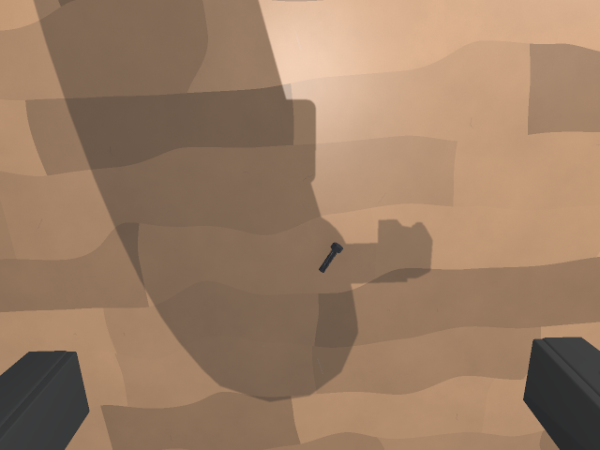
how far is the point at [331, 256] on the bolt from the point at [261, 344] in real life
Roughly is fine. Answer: 11 cm
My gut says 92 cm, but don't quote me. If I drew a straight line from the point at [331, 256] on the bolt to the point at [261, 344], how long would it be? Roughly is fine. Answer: 11 cm
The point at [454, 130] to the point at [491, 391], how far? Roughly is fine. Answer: 27 cm
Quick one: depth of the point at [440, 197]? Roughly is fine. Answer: 35 cm
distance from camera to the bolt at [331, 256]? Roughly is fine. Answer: 36 cm
